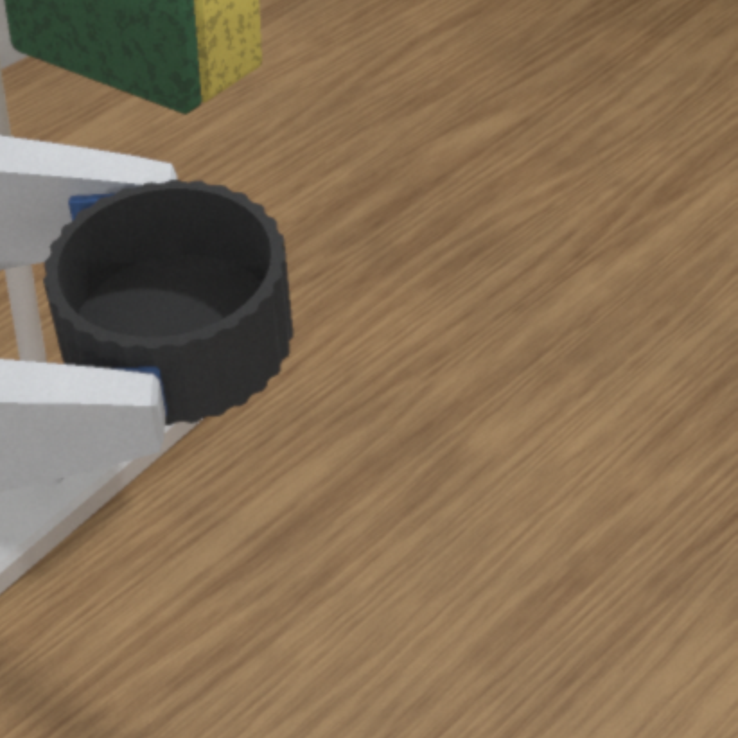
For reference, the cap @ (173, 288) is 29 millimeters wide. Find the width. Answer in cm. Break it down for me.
Physical size = 2.9 cm (your figure)
Answer: 2.9 cm
